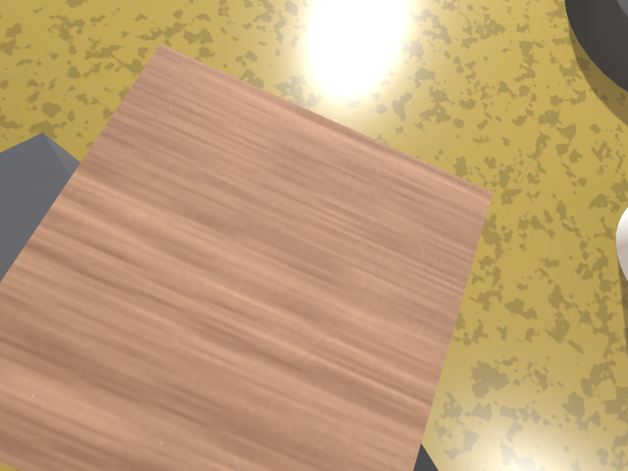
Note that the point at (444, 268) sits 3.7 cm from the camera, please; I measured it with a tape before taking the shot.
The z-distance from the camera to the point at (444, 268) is 3.7 cm.
